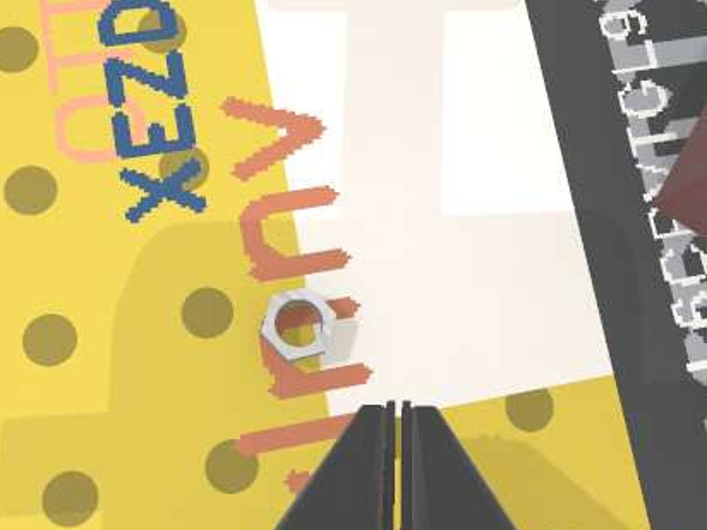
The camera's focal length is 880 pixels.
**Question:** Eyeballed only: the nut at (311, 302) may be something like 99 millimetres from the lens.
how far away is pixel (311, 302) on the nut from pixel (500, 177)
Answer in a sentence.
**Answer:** Measured point to point, pixel (311, 302) on the nut and pixel (500, 177) are 37 millimetres apart.

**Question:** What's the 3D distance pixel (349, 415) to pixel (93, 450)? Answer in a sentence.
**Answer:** A straight line from pixel (349, 415) to pixel (93, 450) would be 36 millimetres long.

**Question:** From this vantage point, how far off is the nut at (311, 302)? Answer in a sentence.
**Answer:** The distance from the camera to the nut at (311, 302) is 127 millimetres.

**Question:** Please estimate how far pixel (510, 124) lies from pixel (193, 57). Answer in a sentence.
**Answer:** The vector from pixel (510, 124) to pixel (193, 57) has a length of 51 millimetres.

